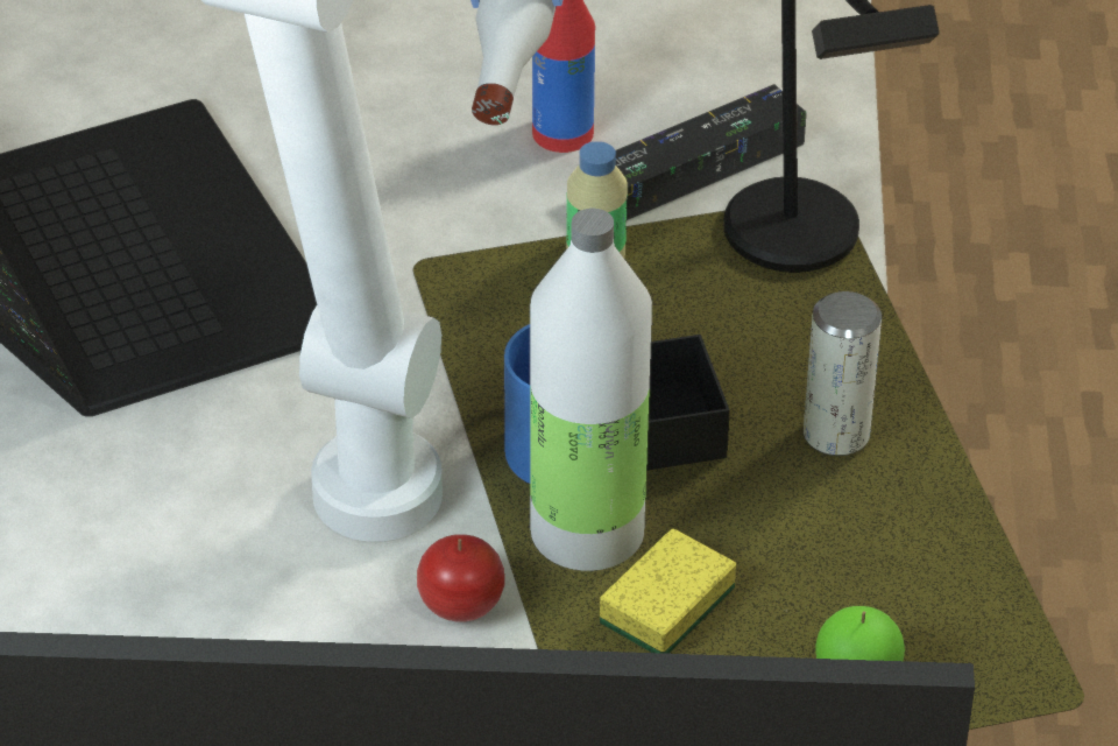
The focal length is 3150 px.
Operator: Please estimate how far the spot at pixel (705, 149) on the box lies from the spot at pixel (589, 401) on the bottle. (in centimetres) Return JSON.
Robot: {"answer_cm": 50}
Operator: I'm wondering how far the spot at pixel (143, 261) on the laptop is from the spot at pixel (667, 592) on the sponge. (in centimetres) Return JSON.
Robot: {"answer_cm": 58}
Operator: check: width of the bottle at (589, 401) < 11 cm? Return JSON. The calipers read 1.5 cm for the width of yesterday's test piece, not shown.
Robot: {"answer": true}
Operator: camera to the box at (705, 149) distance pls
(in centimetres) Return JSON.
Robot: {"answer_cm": 272}
